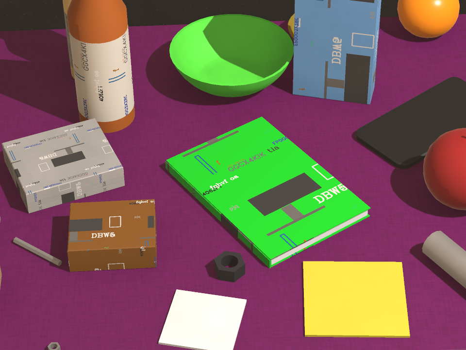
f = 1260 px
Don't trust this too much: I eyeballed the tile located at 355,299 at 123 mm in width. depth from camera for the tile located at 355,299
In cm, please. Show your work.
Real span ≈ 9.2 cm
Endpoints: (304, 299), (405, 299)
Apparent span = 405 - 304 = 101 px
Distance = focal length × real span / apparent span = 1260 × 9.2 / 101 = 114.8 cm
